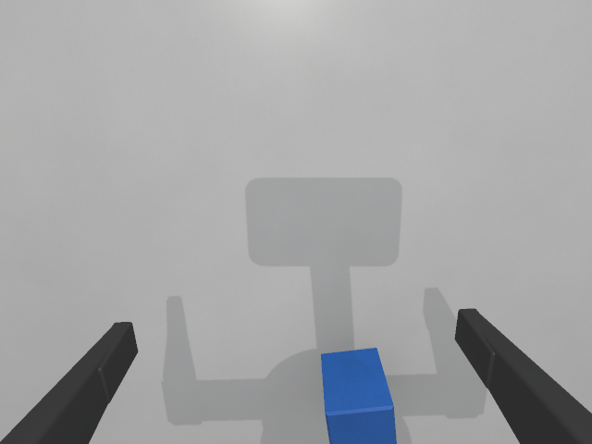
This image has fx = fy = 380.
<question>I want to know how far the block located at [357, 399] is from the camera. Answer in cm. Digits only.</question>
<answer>14.8</answer>
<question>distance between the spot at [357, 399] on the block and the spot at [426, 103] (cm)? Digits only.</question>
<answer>11.5</answer>
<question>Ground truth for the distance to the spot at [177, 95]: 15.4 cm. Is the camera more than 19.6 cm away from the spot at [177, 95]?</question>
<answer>No.</answer>
